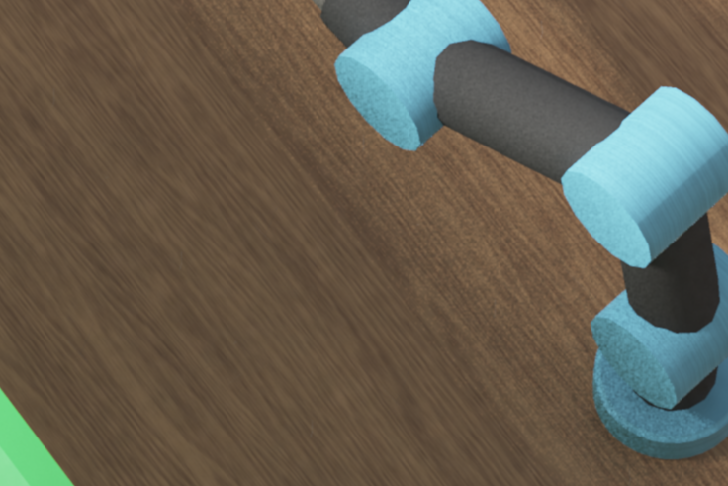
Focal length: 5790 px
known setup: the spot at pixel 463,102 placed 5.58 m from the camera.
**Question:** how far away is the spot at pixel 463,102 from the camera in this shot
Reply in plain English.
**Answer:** Based on your figure, 5.58 m.

